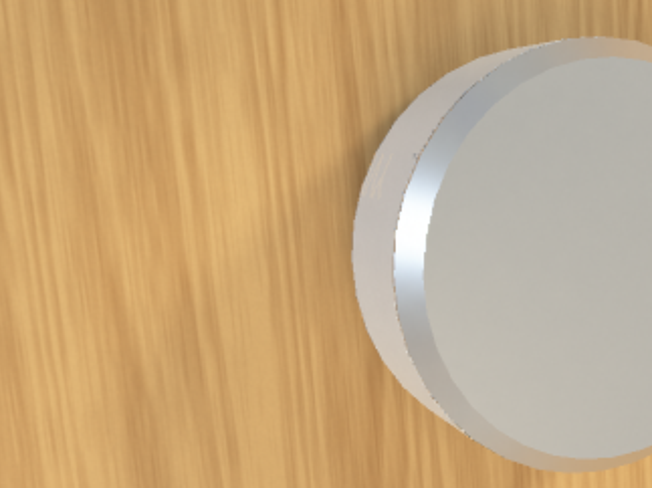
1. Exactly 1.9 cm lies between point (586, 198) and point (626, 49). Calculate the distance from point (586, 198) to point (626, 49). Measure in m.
0.019 m, as you mentioned.
